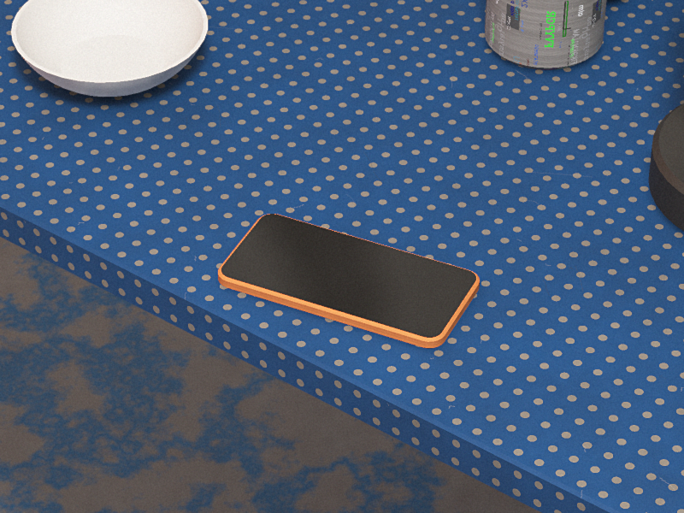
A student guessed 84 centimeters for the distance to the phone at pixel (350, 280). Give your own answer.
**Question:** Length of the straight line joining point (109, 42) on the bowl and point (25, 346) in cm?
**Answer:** 94 centimeters.

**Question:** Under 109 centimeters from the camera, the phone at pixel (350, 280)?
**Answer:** Nope.

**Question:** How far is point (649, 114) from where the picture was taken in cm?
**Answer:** 161 centimeters.

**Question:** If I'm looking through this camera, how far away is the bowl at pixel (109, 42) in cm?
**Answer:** 167 centimeters.

